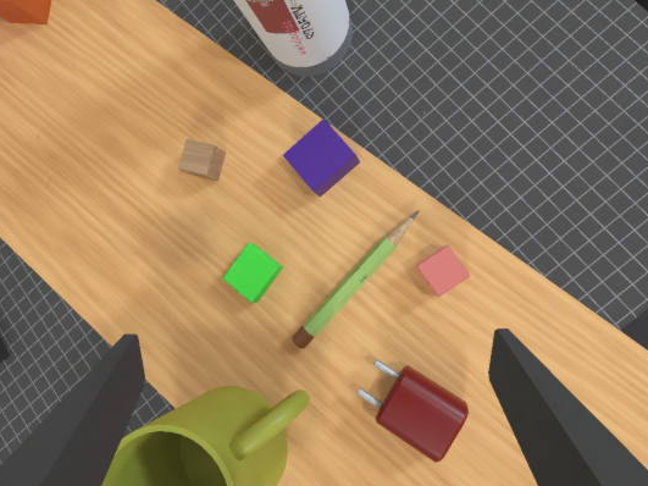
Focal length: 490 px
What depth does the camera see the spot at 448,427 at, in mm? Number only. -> 262
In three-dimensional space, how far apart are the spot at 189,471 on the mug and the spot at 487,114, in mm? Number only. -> 286
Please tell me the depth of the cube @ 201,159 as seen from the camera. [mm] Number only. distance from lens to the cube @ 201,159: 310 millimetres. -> 310
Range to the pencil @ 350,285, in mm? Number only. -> 296
